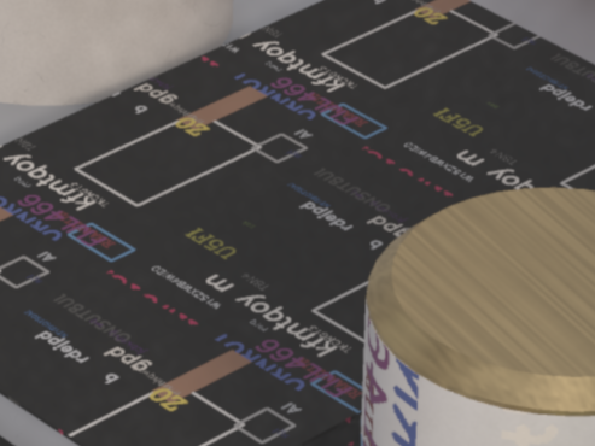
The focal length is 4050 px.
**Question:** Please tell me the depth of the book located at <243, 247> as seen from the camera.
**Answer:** 88.4 cm

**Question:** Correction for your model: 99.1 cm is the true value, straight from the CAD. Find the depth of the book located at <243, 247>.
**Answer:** 99.1 cm

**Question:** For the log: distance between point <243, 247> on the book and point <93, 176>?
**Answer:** 4.9 cm

